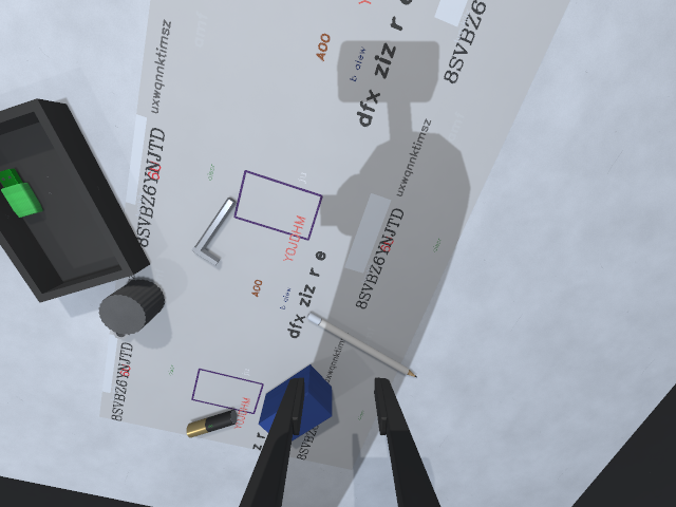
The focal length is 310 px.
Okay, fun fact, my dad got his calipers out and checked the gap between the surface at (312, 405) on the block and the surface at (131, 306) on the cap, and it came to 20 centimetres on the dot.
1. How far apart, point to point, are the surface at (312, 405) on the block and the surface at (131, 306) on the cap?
It comes to 20 centimetres.
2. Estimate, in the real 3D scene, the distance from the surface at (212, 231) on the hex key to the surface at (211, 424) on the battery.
23.2 centimetres
